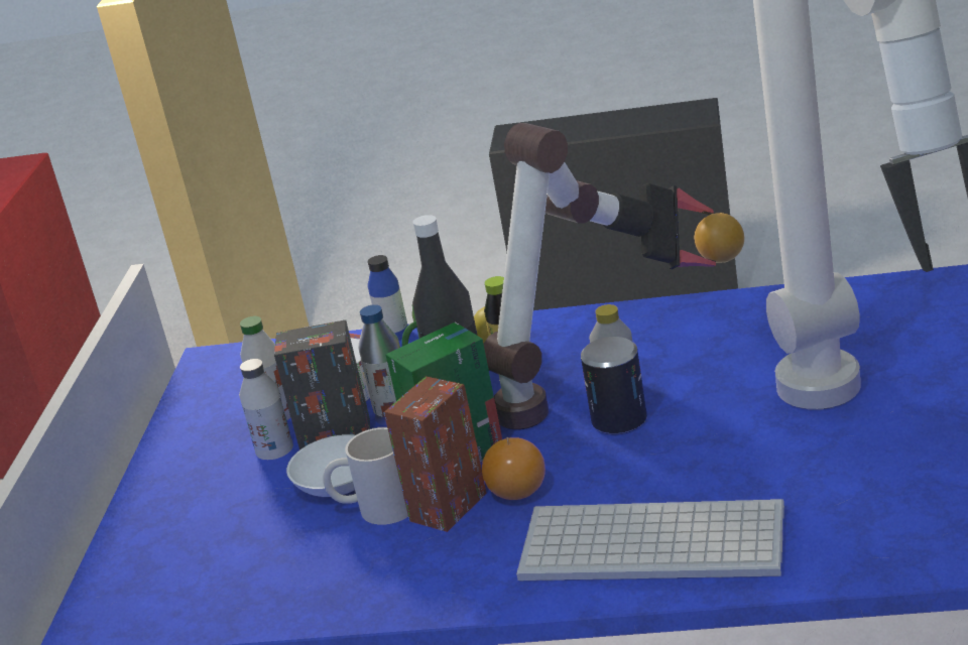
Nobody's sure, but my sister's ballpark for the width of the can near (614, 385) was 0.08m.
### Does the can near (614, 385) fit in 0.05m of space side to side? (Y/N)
N

